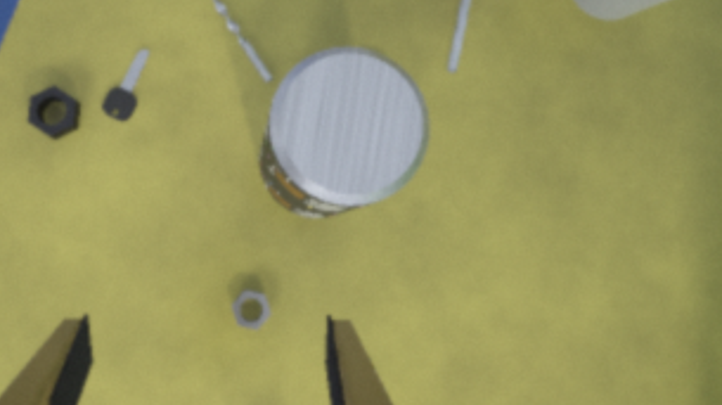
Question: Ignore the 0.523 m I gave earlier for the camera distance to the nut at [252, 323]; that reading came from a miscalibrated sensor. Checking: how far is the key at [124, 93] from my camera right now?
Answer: 0.363 m.

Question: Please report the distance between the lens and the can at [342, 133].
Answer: 0.265 m.

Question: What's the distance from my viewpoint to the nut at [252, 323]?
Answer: 0.363 m.

